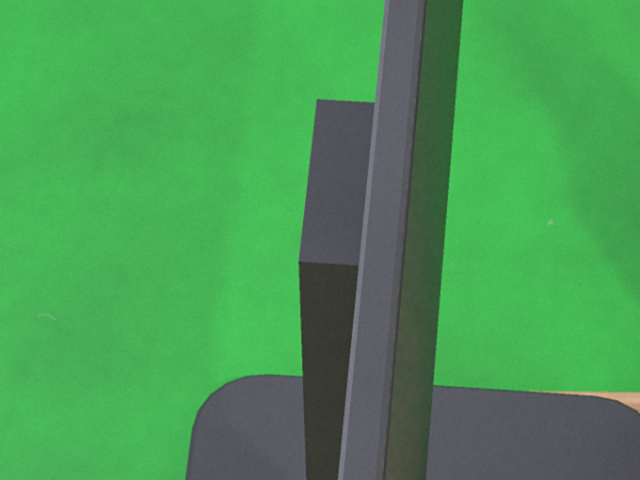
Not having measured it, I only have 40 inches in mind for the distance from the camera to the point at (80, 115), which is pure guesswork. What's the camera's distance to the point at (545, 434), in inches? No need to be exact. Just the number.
43

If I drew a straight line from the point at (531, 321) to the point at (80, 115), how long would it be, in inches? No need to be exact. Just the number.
8

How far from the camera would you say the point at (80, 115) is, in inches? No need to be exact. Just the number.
47

